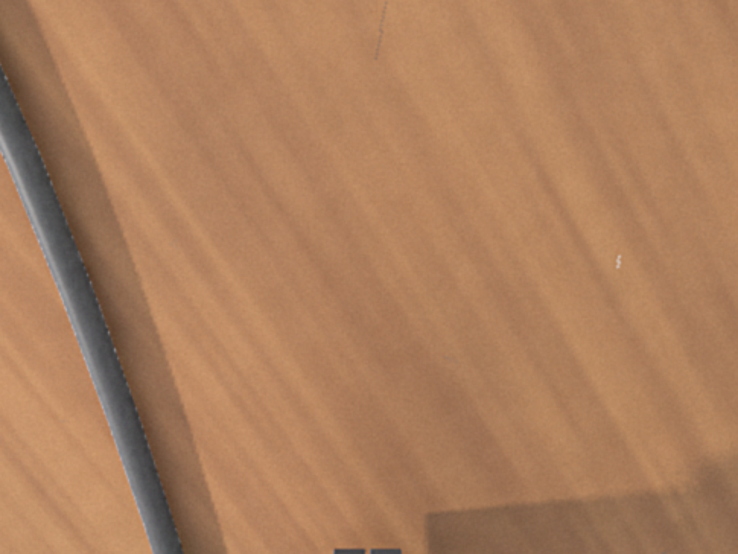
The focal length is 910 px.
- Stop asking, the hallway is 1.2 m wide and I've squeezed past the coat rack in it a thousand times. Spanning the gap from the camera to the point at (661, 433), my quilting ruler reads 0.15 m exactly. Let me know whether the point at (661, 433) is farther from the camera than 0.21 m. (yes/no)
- no
